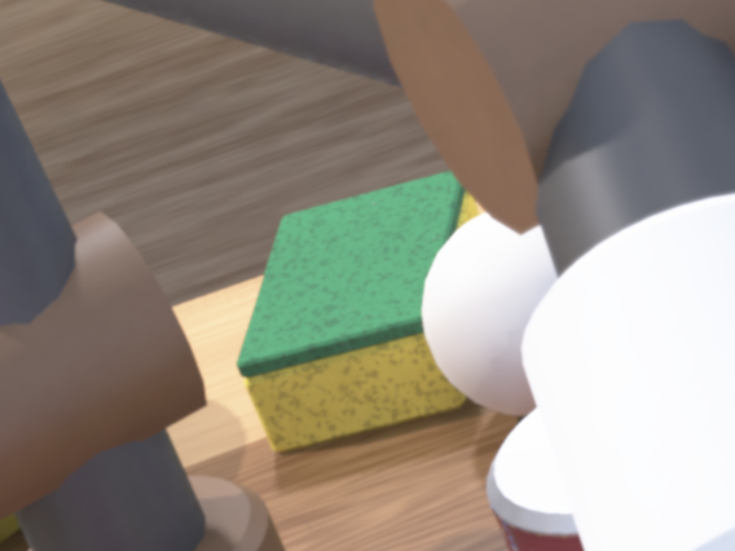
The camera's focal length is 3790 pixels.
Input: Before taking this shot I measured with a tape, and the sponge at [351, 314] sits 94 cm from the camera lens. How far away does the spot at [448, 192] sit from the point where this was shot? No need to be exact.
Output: 98 cm.
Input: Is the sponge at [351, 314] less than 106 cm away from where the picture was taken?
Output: Yes.
